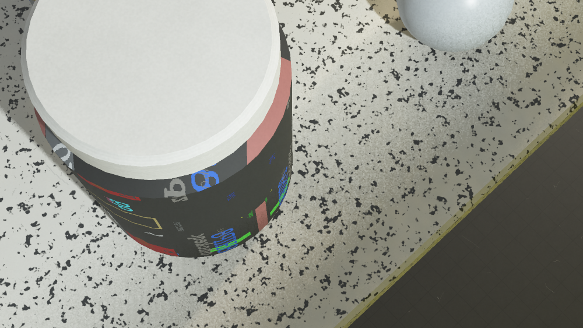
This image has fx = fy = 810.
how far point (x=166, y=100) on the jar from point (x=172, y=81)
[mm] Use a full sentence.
The distance from point (x=166, y=100) on the jar to point (x=172, y=81) is 5 millimetres.
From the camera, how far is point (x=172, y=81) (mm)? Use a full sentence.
The range from the camera to point (x=172, y=81) is 200 millimetres.
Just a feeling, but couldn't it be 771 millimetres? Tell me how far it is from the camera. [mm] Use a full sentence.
Along the camera's viewing axis, point (x=172, y=81) is 200 millimetres out.
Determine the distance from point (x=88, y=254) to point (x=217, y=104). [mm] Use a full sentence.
The Euclidean distance from point (x=88, y=254) to point (x=217, y=104) measures 117 millimetres.
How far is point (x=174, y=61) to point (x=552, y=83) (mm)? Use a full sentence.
The segment joining point (x=174, y=61) and point (x=552, y=83) has a length of 169 millimetres.
